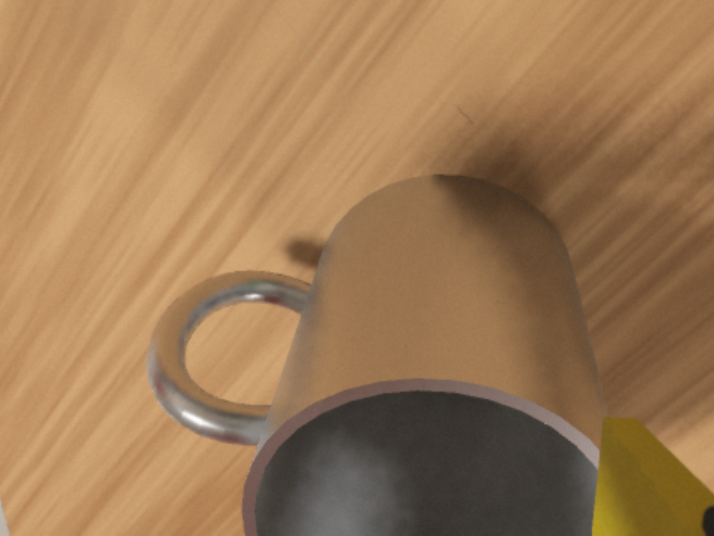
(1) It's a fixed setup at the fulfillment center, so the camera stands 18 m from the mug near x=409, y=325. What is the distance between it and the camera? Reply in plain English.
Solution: About 17.7 cm, going by the photo. Is 18 m a typo?
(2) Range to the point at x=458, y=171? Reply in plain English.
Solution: It's about 25 cm away.
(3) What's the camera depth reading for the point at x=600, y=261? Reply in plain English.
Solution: About 25.9 cm from the camera.
